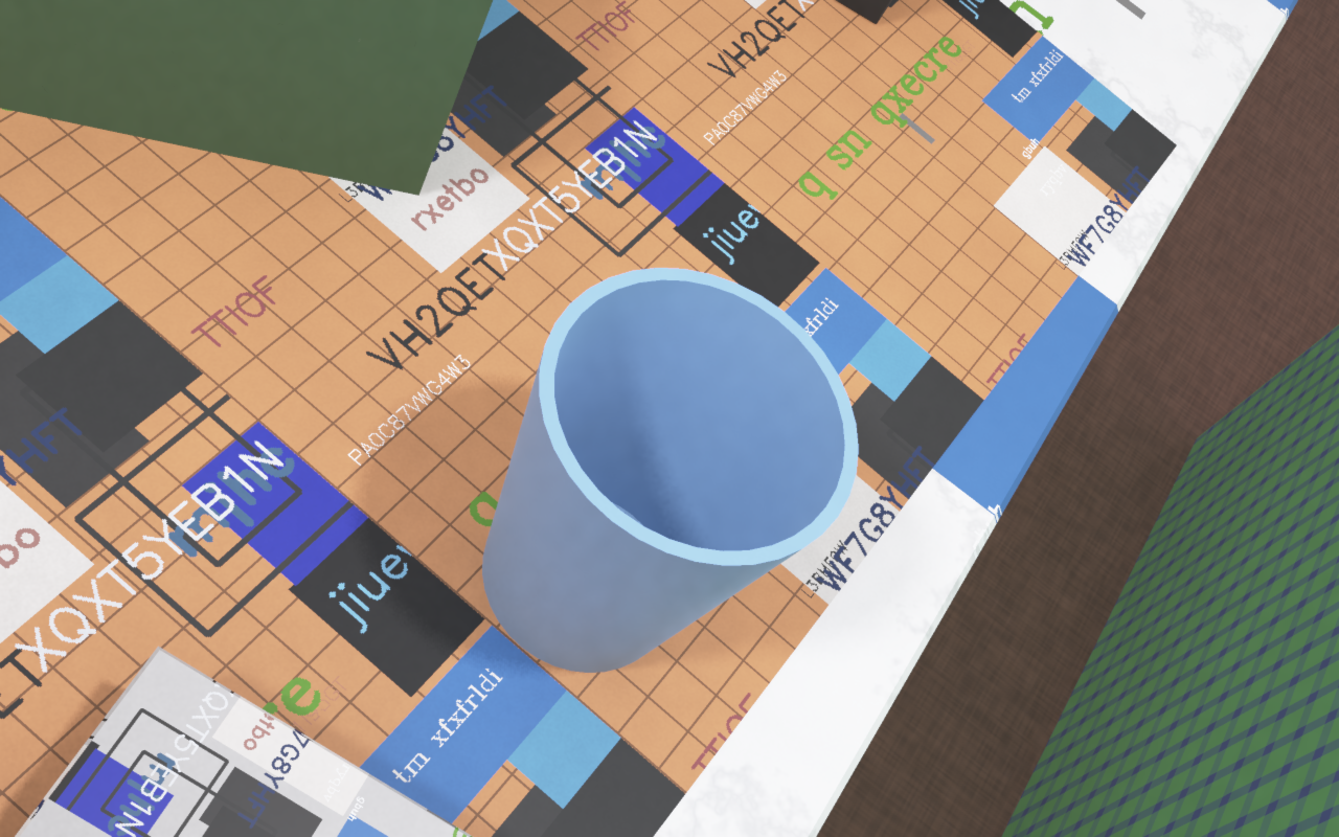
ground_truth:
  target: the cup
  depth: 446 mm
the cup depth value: 446 mm
